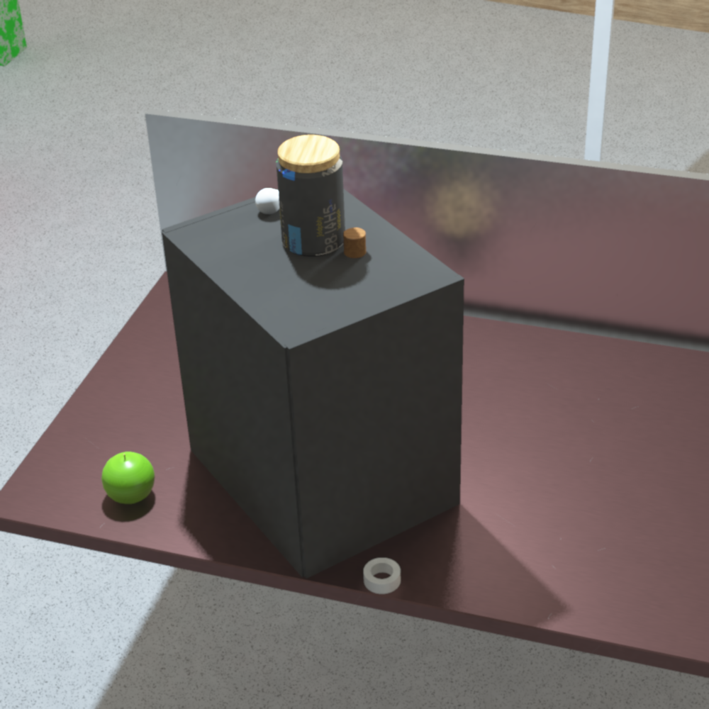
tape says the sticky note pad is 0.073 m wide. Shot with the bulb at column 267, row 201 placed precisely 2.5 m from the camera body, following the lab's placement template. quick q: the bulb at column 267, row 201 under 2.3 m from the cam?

No.

